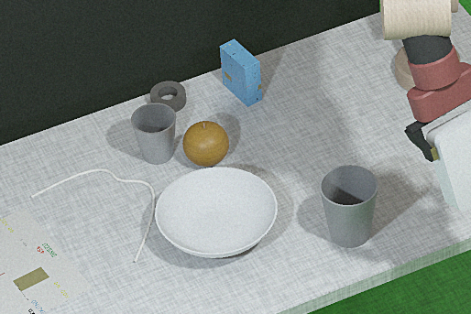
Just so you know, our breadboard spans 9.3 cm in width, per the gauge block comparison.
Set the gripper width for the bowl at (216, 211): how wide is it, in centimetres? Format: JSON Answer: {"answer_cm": 18}
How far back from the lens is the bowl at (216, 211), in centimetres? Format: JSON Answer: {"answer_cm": 331}
